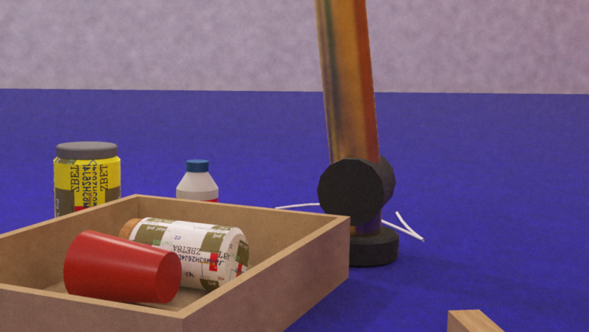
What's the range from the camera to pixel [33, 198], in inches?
About 56in
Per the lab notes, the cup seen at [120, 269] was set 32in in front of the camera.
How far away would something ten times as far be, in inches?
320in
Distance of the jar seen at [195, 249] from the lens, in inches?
About 35in
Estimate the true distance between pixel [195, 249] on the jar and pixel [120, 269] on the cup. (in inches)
About 4in
